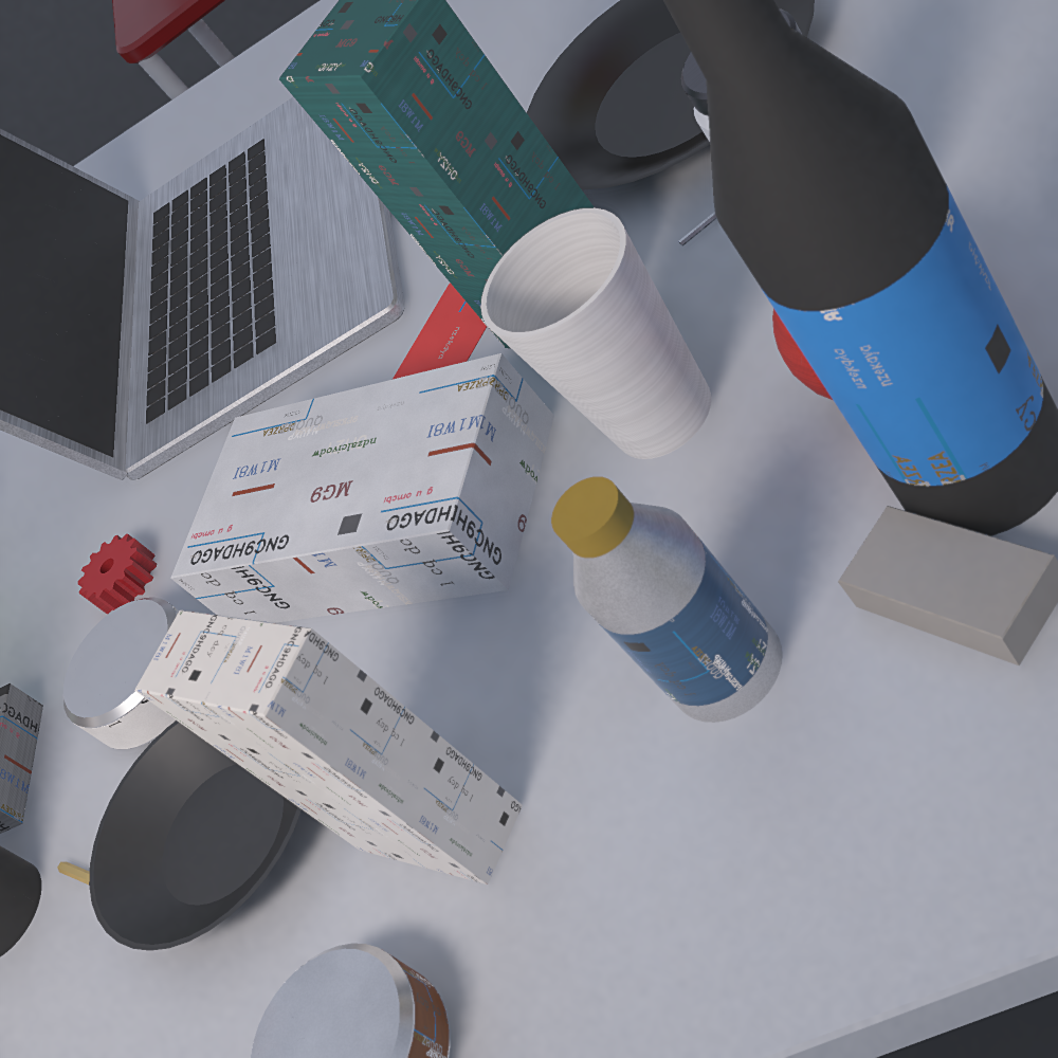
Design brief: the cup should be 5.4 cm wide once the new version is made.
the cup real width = 6.8 cm
